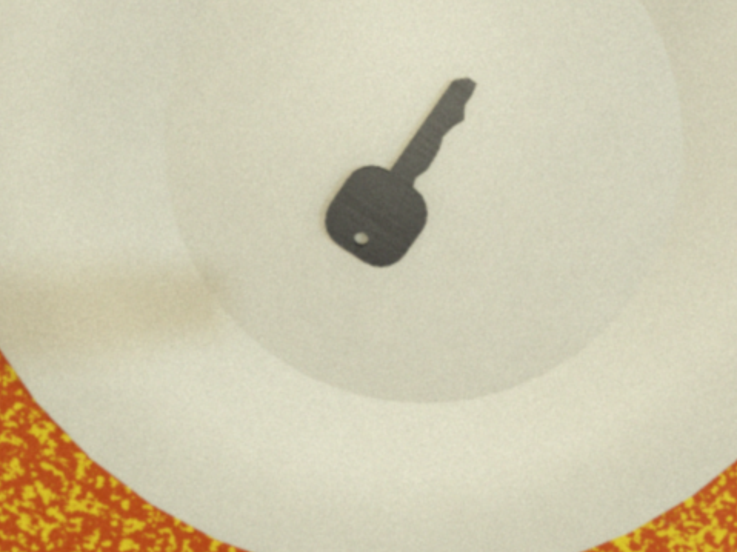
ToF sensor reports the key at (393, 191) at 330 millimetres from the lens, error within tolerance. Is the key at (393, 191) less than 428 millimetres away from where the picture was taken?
Yes.
